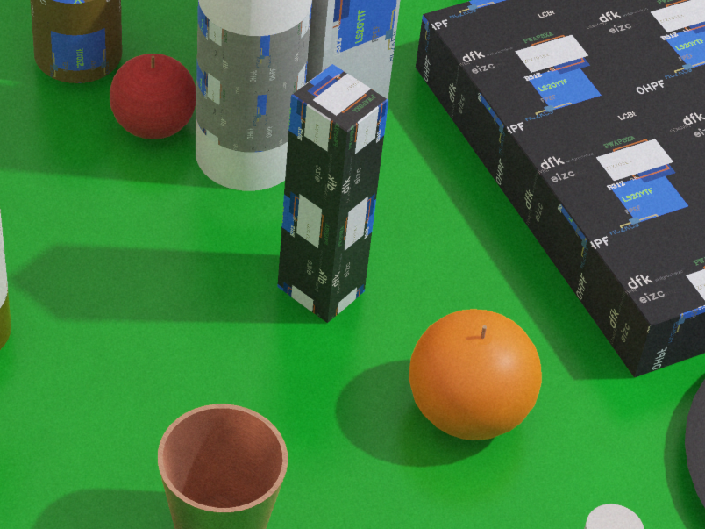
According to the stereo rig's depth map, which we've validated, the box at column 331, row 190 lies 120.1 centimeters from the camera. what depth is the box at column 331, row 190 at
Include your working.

Distance = 120.1 cm (your figure)
There's nothing to calculate: the depth is 120.1 cm.
